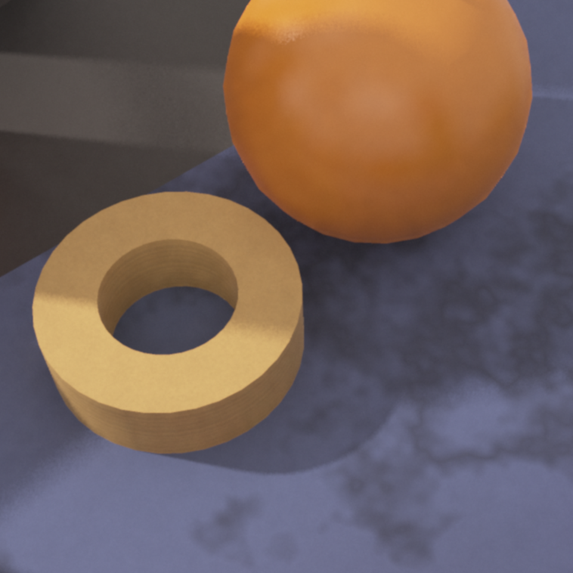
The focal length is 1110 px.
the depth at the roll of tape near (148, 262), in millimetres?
265mm.
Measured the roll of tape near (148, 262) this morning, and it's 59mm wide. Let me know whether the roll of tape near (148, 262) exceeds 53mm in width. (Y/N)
Y.
